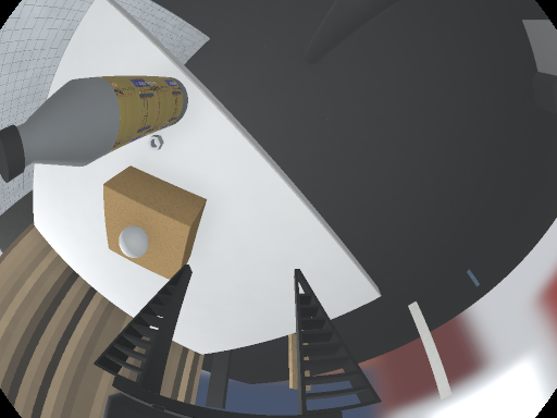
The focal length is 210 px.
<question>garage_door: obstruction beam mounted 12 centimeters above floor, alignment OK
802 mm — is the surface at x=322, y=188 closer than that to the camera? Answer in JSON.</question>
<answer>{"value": false}</answer>
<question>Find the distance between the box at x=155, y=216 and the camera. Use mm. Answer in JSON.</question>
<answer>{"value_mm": 225}</answer>
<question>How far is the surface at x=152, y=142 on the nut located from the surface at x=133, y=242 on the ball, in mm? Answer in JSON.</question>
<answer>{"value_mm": 138}</answer>
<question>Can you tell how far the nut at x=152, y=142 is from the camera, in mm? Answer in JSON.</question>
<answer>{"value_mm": 240}</answer>
